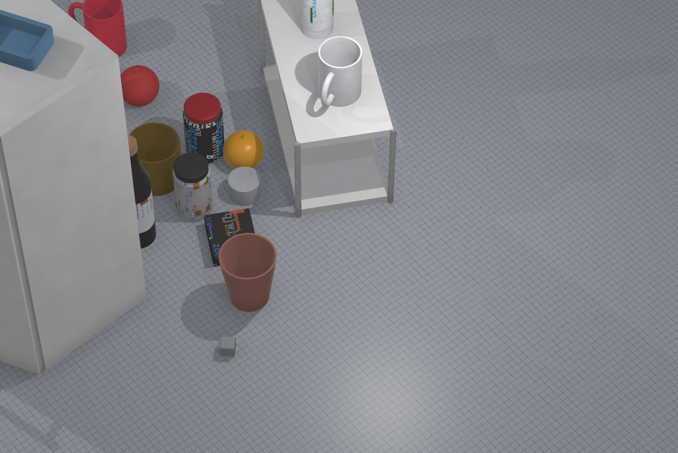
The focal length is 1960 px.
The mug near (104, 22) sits 3.39 metres from the camera.
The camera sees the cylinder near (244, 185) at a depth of 3.24 metres.
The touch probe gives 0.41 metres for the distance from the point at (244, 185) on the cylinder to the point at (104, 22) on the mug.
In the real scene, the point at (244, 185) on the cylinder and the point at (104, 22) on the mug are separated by 0.41 metres, point to point.
